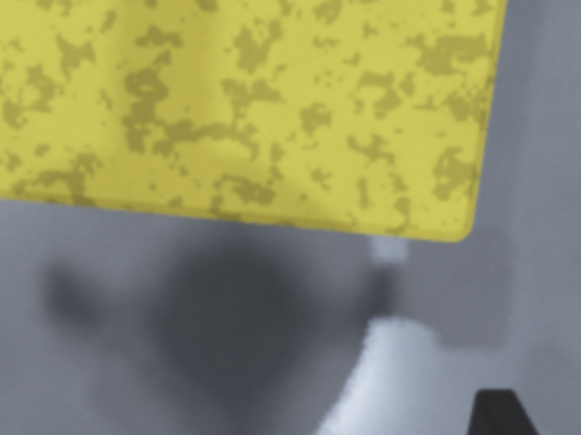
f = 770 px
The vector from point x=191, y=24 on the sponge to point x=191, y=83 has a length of 0.01 metres.
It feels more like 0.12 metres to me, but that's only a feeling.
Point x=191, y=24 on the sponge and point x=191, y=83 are 0.01 metres apart.
